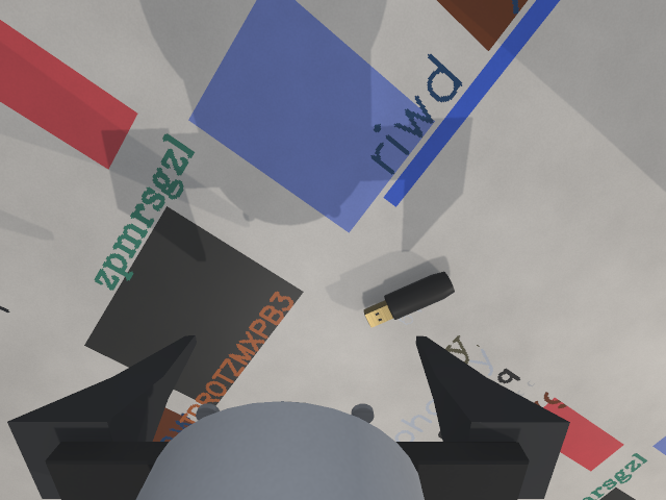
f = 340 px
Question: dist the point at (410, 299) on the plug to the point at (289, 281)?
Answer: approximately 5.8cm

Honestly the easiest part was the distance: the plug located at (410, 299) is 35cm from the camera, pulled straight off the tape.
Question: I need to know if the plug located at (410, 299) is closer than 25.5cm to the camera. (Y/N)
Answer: N

